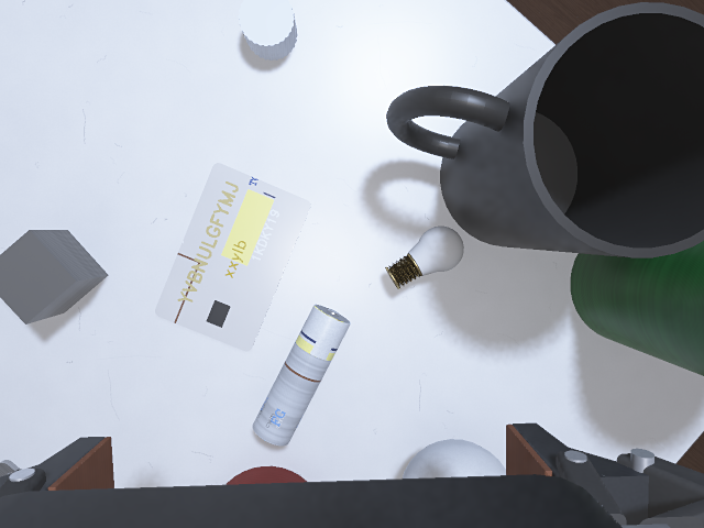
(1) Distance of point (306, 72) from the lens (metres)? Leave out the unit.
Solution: 0.238
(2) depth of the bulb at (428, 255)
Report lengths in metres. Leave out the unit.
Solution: 0.226
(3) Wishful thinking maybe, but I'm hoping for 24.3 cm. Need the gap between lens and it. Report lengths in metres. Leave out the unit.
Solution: 0.226
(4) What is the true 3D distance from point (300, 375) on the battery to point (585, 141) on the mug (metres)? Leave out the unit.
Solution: 0.181
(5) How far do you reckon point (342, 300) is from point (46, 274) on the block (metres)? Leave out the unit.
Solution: 0.139
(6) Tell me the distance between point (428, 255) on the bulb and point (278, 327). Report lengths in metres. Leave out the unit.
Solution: 0.087
